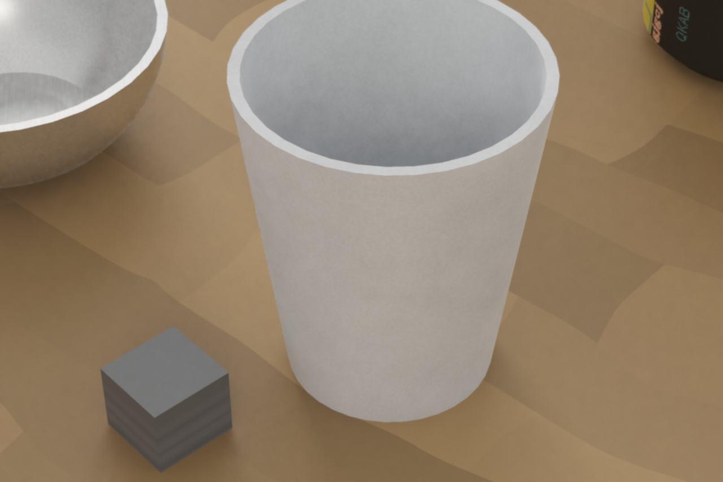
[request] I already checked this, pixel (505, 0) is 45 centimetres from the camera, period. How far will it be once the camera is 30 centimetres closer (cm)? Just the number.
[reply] 15
